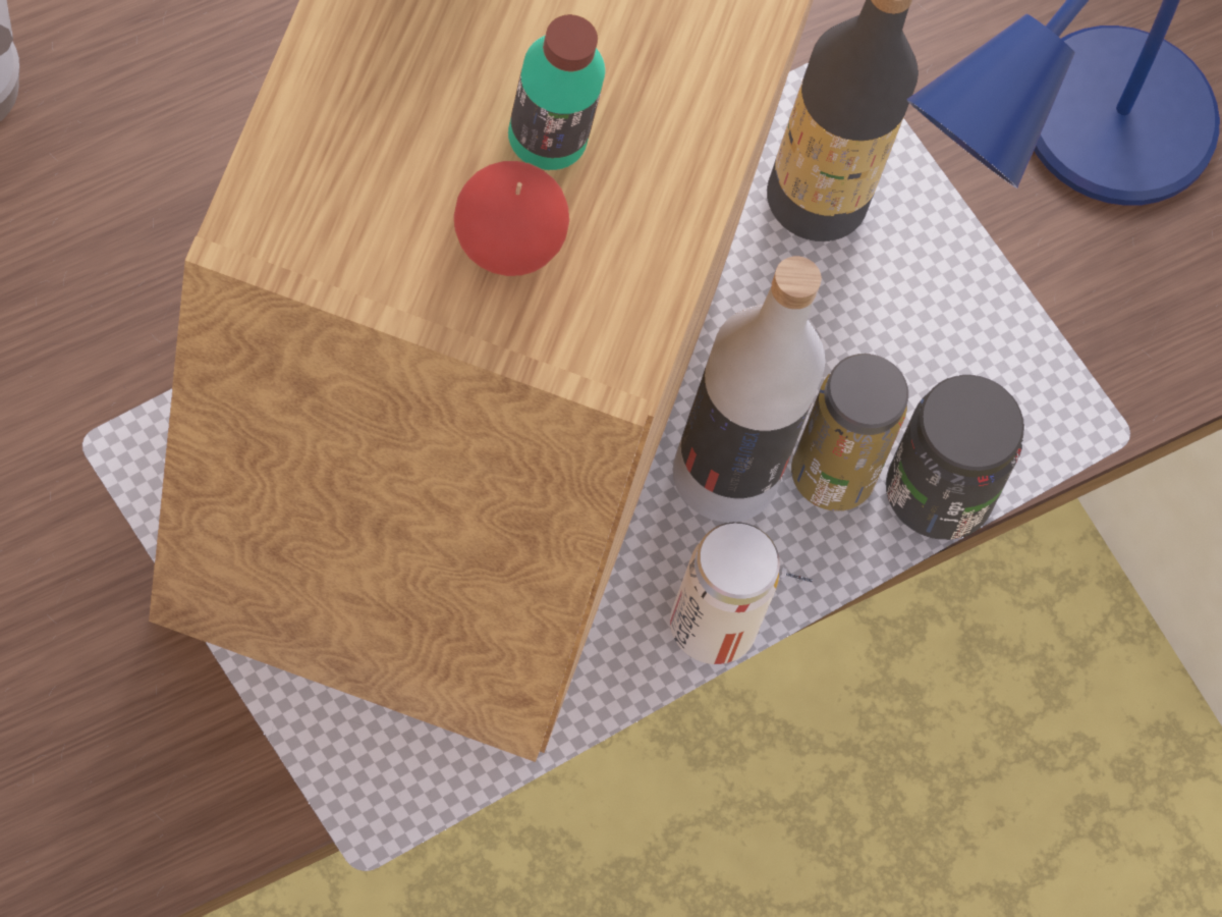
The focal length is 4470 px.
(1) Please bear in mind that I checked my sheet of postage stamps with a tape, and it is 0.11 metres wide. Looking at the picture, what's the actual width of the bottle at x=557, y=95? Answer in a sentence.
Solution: The width of the bottle at x=557, y=95 is 0.05 metres.
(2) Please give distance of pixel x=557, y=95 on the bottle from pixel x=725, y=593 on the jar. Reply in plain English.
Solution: Straight-line distance, pixel x=557, y=95 on the bottle to pixel x=725, y=593 on the jar: 0.53 metres.
